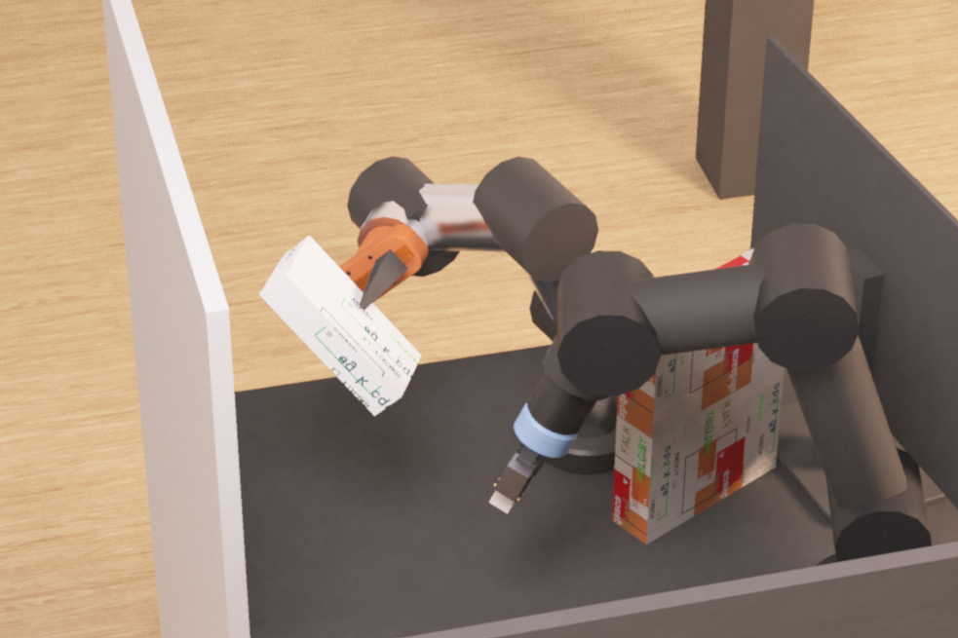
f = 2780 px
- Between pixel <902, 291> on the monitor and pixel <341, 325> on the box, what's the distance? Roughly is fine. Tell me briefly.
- It comes to 0.6 metres.
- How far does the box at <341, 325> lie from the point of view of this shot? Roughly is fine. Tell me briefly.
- It's roughly 2.9 metres from the lens.
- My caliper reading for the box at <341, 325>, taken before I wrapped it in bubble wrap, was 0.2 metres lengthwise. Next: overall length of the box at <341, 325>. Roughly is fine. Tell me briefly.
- It's 0.2 metres long.
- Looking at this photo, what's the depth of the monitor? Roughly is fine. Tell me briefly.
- That's 3.2 metres.
